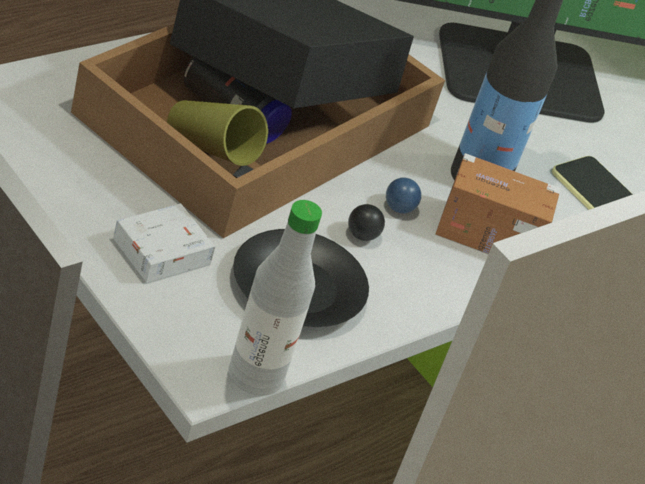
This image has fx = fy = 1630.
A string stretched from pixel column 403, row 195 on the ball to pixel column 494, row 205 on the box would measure 0.11 meters.
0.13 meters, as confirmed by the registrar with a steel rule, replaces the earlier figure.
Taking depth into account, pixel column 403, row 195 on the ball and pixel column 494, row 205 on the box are 0.13 meters apart.
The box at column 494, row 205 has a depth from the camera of 2.23 meters.
